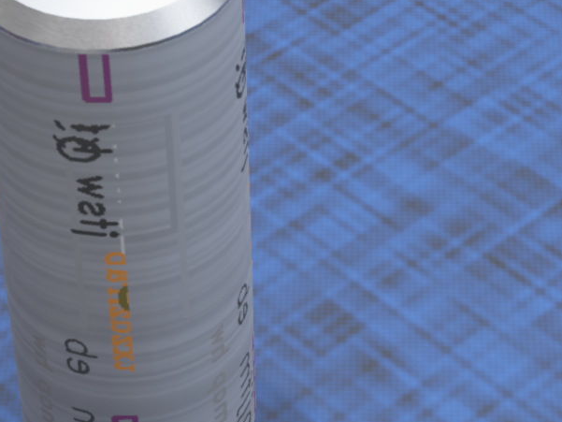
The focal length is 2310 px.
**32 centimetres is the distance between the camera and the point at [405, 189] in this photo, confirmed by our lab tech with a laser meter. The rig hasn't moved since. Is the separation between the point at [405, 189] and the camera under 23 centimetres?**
no

